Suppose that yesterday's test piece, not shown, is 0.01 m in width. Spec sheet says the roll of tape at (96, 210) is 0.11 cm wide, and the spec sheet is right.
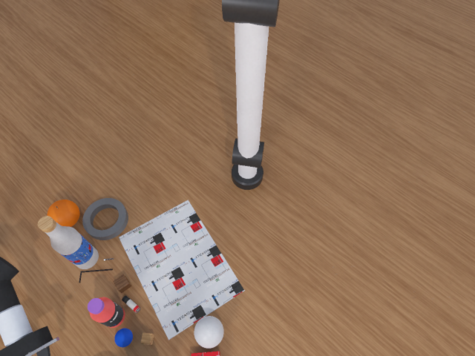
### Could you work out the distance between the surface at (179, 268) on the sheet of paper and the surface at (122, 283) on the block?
0.14 m

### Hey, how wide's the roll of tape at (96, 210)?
That 0.11 cm doesn't fit this picture. I'd estimate 0.11 m.

